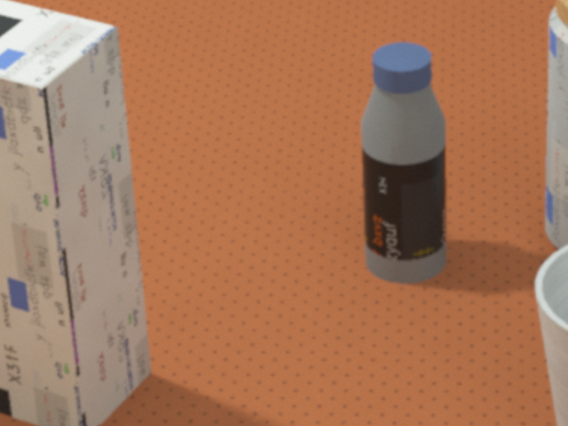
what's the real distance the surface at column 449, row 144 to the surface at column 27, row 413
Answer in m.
0.33 m.
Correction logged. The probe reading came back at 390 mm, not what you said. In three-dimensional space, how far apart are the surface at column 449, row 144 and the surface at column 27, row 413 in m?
0.39 m.
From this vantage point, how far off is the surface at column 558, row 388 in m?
1.218 m.
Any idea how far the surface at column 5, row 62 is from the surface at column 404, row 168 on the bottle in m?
0.285 m.
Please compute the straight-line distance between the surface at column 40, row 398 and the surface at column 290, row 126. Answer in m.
0.357 m.
